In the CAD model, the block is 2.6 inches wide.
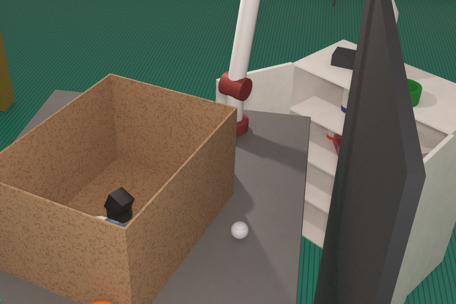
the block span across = 2.6 inches
